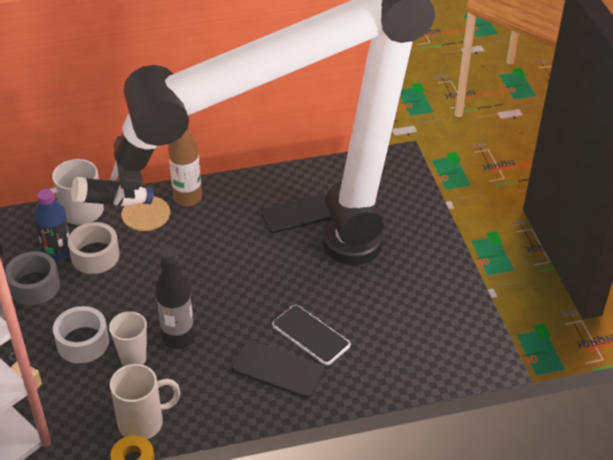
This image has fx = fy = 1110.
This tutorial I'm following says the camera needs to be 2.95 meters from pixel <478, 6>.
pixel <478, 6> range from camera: 3.61 meters
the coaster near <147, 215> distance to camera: 2.3 meters
